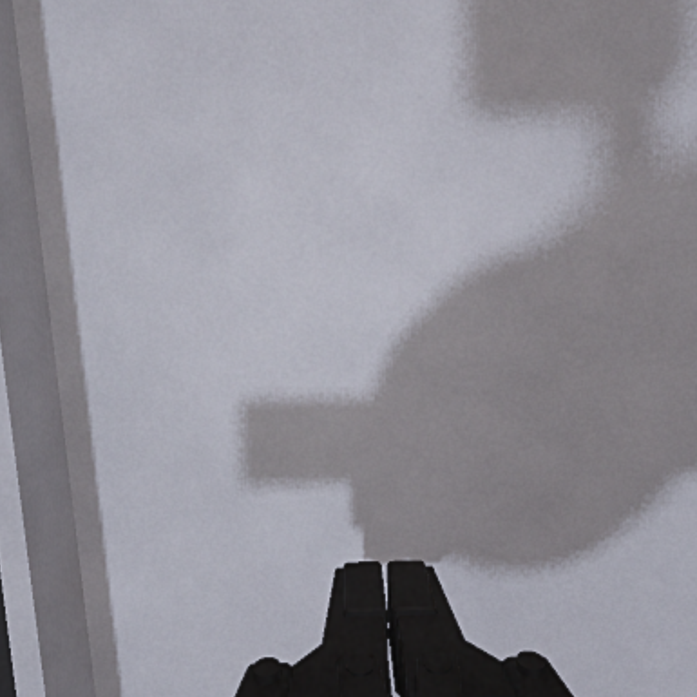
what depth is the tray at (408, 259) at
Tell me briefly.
Along the camera's viewing axis, the tray at (408, 259) is 14.4 cm out.
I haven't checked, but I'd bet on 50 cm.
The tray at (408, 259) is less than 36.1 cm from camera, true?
Yes.
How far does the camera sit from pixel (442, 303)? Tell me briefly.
The depth of pixel (442, 303) is 14.6 cm.
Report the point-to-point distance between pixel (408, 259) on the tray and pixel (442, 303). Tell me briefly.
The segment joining pixel (408, 259) on the tray and pixel (442, 303) has a length of 1.4 cm.
